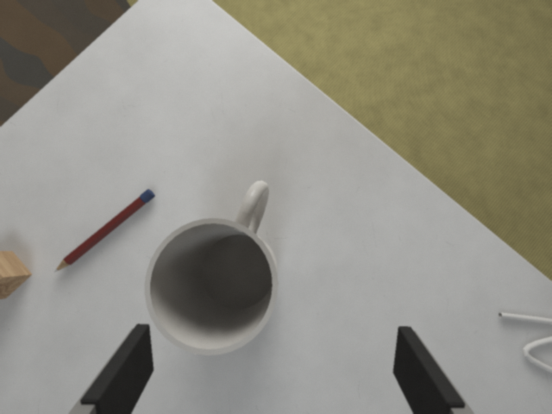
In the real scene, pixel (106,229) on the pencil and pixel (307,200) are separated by 19 centimeters, point to point.
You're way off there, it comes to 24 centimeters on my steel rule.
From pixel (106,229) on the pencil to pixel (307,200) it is 24 centimeters.
